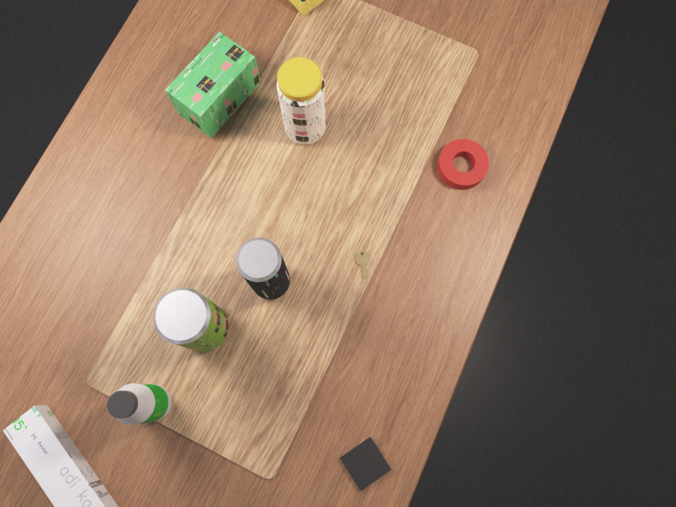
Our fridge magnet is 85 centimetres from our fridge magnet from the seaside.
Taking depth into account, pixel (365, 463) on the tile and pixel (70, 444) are 37.6 centimetres apart.
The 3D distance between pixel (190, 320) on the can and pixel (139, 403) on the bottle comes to 11 centimetres.
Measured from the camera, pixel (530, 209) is 156.3 centimetres away.
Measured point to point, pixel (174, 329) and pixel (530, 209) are 116.6 centimetres apart.
